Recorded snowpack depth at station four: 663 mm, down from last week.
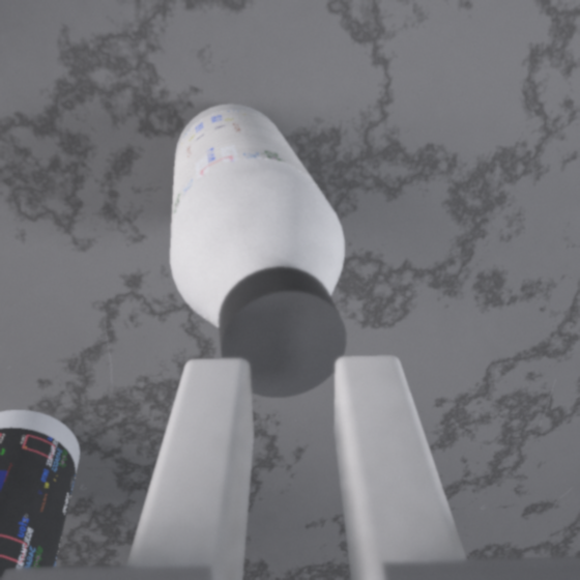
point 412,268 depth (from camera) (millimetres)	320
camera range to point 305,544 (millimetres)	419
